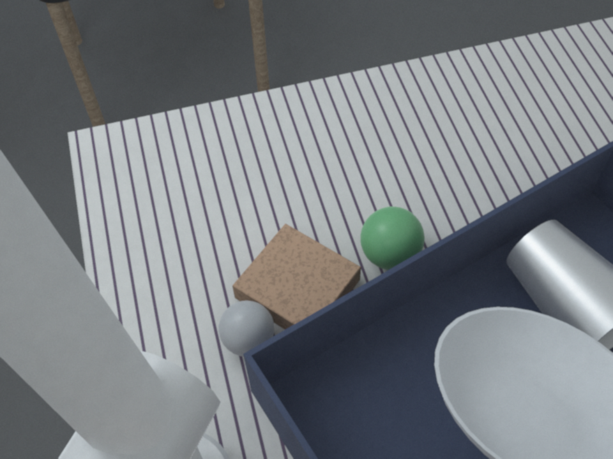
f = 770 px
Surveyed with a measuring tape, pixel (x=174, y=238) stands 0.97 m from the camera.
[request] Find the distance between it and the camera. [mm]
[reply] 970
